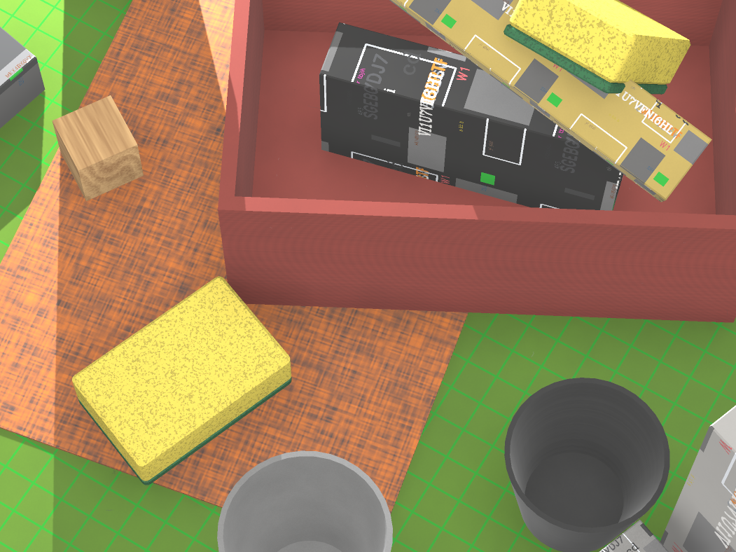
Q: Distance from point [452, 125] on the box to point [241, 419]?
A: about 21 centimetres
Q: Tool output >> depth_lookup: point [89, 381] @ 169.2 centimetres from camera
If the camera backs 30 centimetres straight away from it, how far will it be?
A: 199.2 centimetres
